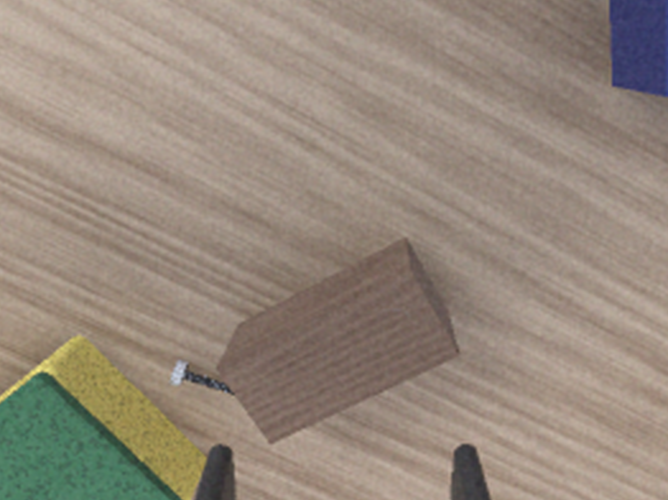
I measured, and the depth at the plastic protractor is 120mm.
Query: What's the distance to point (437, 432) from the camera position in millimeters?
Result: Point (437, 432) has a depth from the camera of 231mm.
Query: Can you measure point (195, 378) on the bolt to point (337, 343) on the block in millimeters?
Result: The segment joining point (195, 378) on the bolt and point (337, 343) on the block has a length of 67mm.
